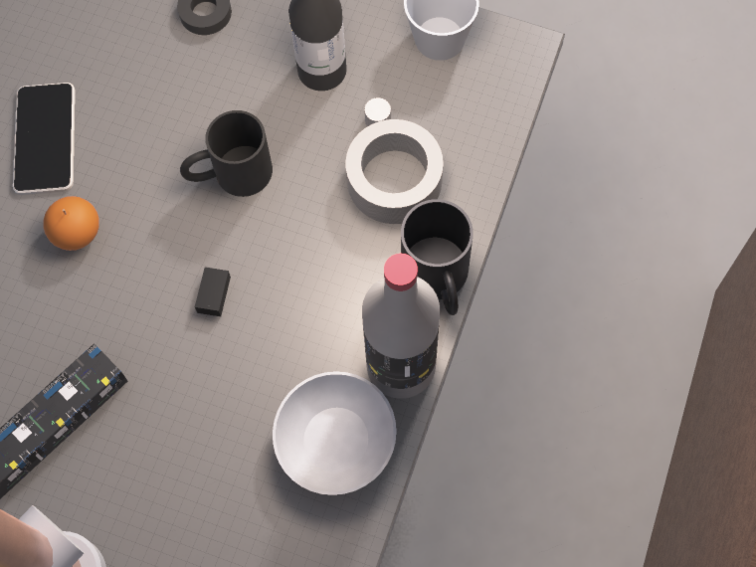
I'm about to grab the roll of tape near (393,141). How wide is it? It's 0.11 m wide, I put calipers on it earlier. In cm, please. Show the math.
Physical size = 11.0 cm (as stated)
No estimate is needed, so the answer is 11.0 cm.
